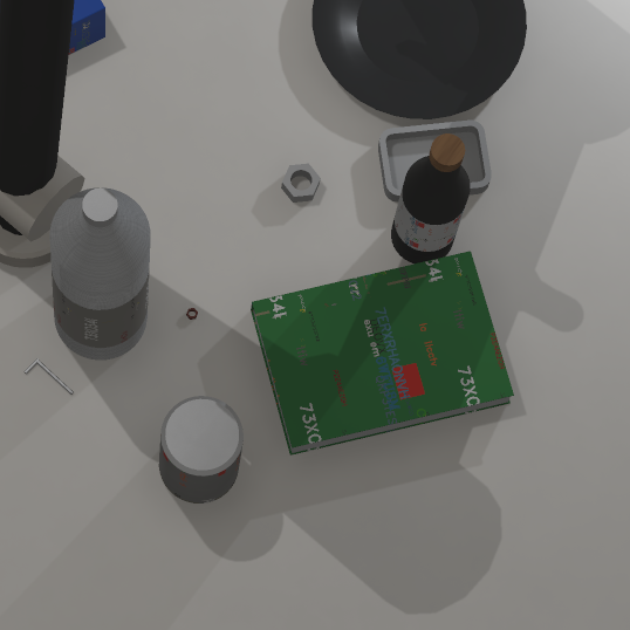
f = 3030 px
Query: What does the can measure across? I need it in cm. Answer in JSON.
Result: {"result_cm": 7}
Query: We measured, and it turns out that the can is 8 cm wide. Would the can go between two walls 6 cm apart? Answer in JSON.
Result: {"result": false}
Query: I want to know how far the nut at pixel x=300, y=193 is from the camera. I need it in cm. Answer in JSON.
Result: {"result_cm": 316}
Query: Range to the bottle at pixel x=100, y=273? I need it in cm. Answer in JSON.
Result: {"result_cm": 287}
